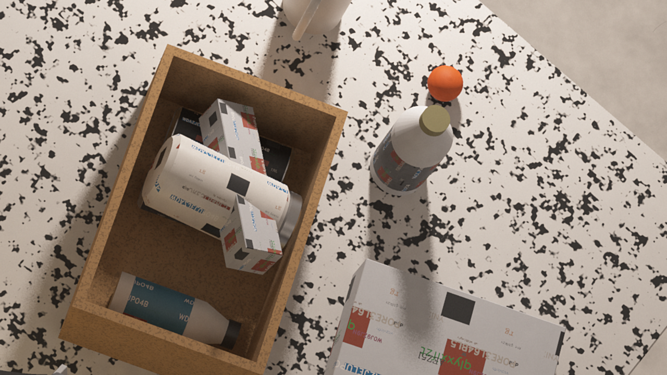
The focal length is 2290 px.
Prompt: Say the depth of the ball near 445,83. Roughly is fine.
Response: 2.5 m

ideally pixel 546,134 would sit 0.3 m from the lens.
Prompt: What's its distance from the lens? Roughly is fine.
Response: 2.6 m

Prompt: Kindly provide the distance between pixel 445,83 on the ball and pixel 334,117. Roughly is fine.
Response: 0.2 m

